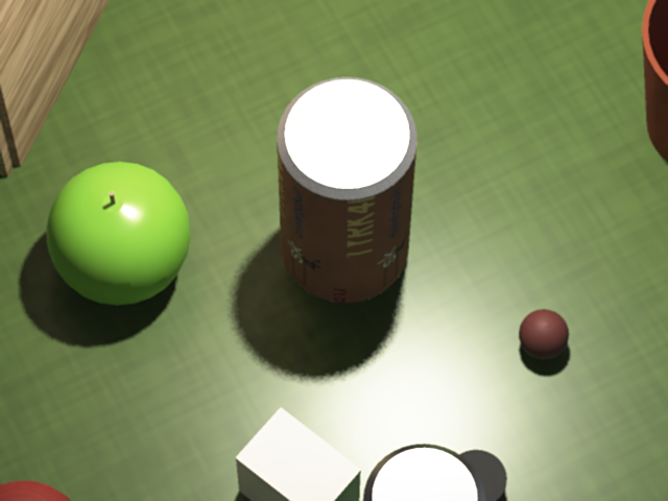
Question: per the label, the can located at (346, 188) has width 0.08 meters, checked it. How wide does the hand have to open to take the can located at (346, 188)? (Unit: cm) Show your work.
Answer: Real size = 8.0 cm (from the question)
Answer: 8.0 cm
